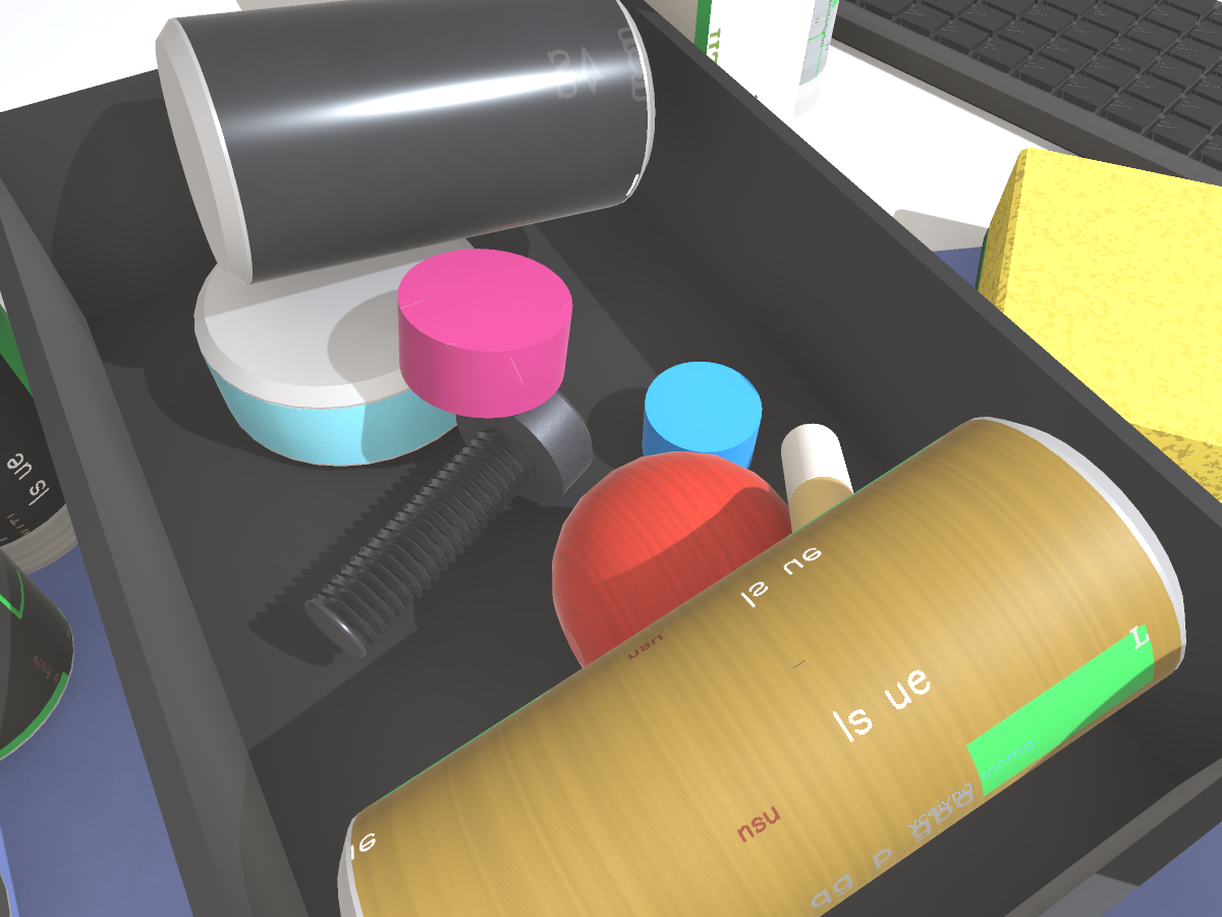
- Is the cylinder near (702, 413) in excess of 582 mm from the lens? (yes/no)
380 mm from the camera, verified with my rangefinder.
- no
